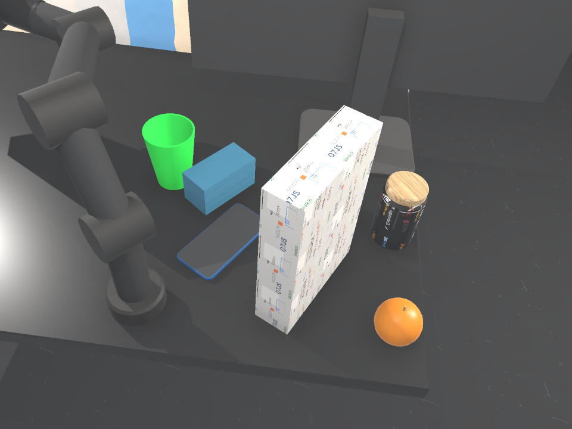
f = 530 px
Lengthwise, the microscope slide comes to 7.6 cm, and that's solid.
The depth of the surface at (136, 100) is 106.7 cm.
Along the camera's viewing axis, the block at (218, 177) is 85.9 cm out.
